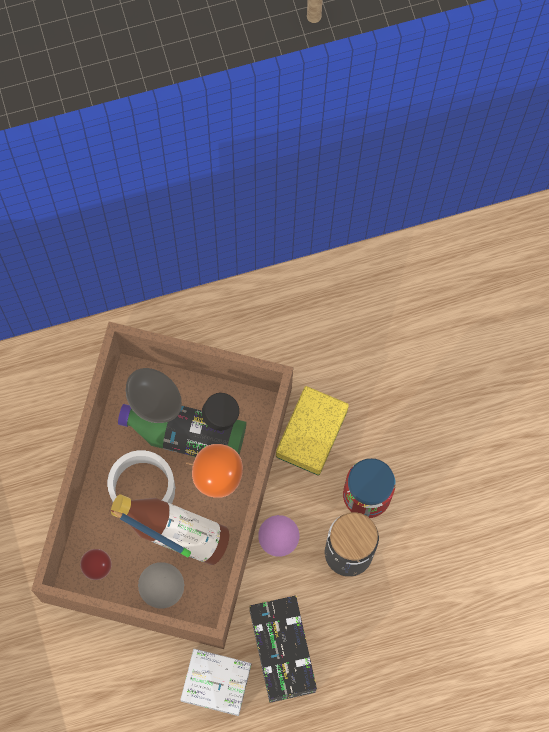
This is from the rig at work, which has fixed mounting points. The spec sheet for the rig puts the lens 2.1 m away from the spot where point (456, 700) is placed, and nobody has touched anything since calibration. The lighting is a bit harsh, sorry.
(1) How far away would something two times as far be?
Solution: 4.2 m
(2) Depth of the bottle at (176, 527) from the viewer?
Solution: 2.07 m
